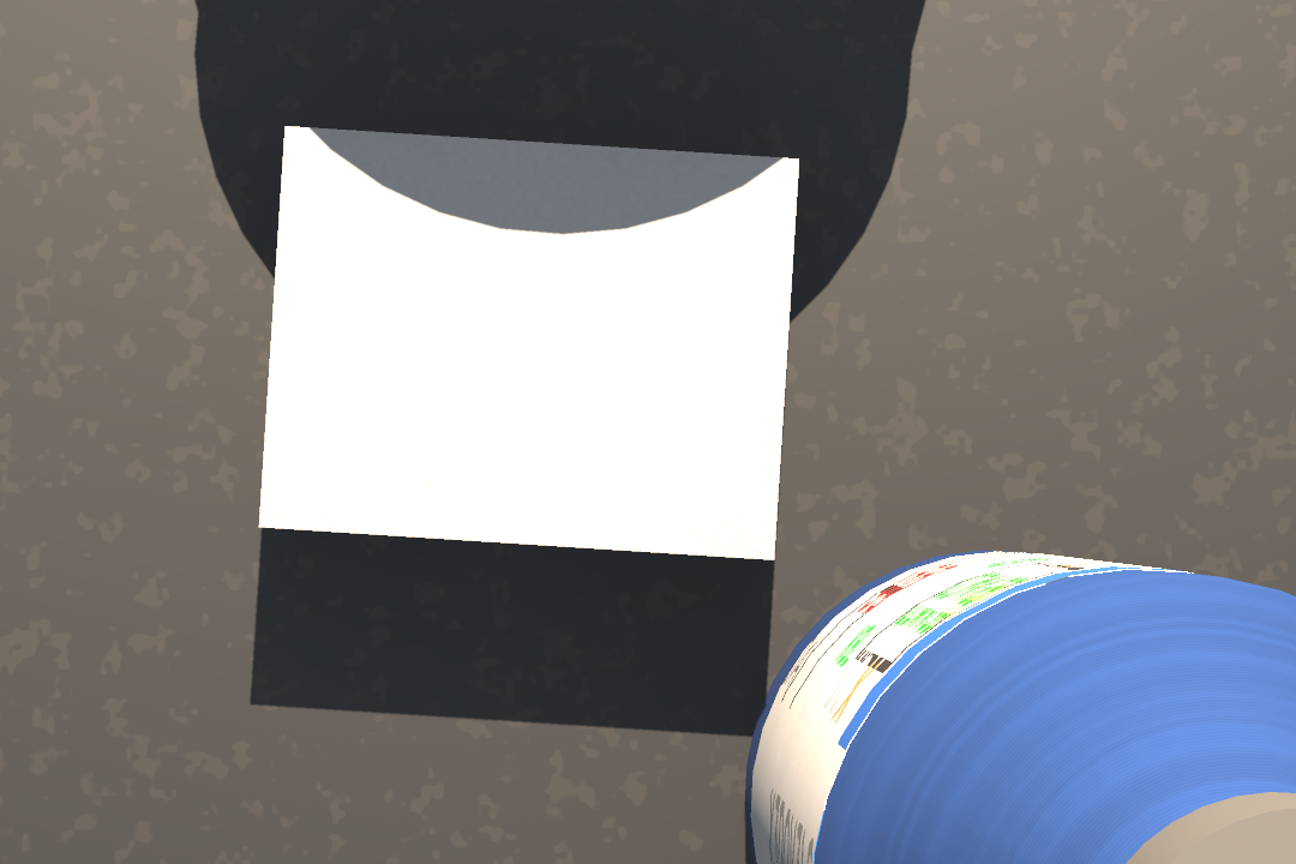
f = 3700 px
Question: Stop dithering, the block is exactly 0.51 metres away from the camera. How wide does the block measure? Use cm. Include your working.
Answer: Distance from the camera = 51.0 cm (as stated)
Opposite edges: (271, 326), (786, 359)
Span in the image = sqrt((786 - 271)**2 + (359 - 326)**2) = 516 px
Physical span = distance from the camera * span in the image / focal length = 51.0 * 516 / 3700 = 7.1 cm
